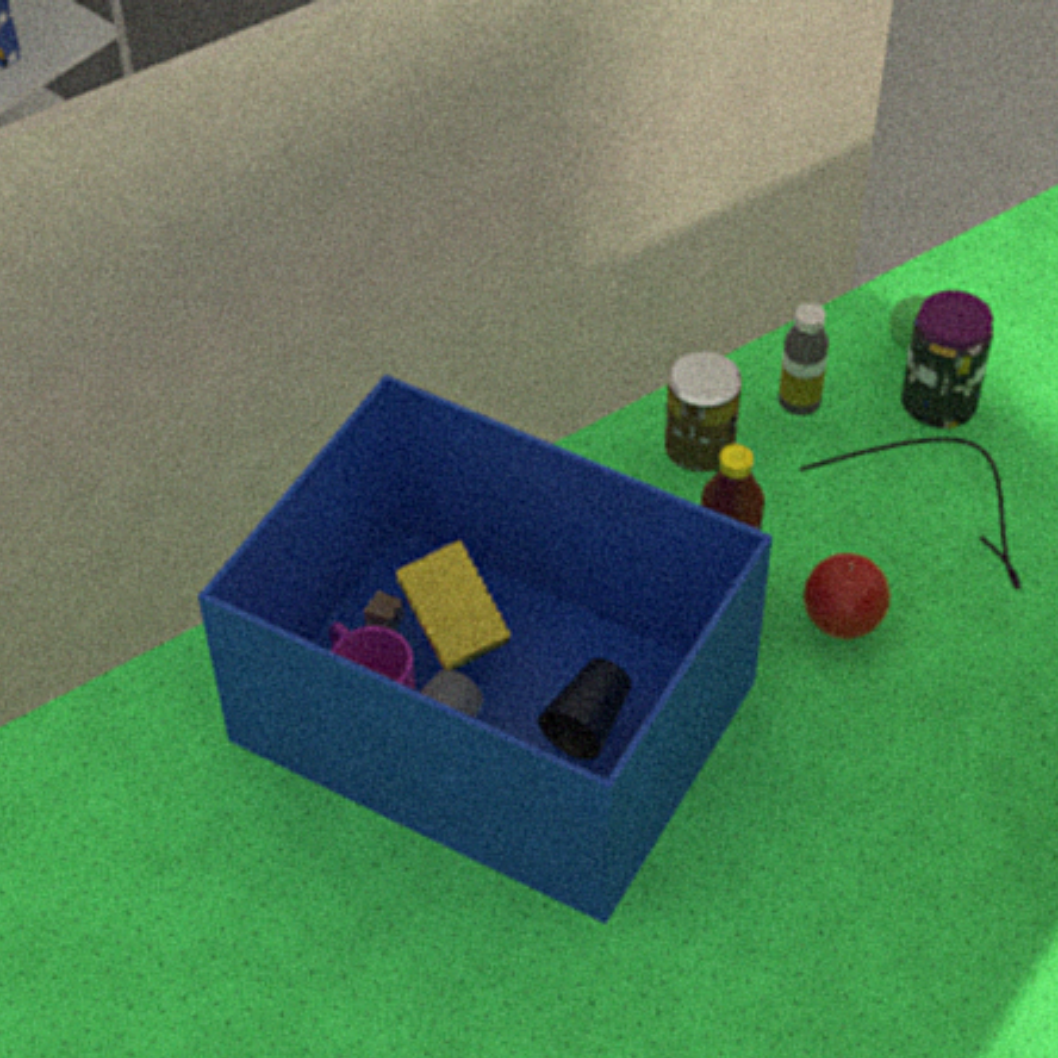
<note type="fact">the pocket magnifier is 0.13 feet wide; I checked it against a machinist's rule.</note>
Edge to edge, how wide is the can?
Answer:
approximately 0.2 feet
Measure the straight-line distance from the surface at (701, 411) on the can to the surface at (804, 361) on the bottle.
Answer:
approximately 0.5 feet
